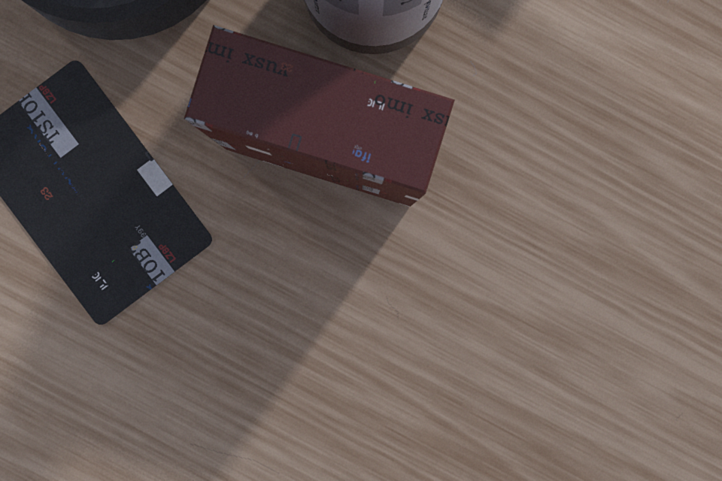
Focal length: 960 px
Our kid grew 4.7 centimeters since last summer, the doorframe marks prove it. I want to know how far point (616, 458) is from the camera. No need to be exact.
about 36 centimeters
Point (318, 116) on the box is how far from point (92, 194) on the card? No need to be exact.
about 12 centimeters
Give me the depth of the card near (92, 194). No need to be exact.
about 36 centimeters
